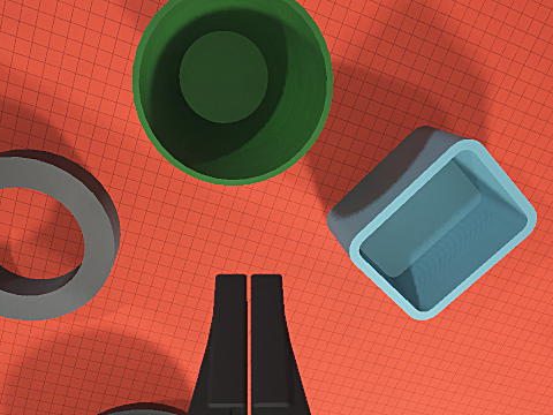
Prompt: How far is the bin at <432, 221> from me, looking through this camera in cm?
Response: Roughly 34.8 cm

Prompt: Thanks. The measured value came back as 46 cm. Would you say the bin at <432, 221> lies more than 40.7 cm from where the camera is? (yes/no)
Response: Yes

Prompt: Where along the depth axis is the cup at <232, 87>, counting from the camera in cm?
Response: Roughly 38.5 cm

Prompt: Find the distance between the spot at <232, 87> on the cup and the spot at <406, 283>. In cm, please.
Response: Roughly 25.5 cm

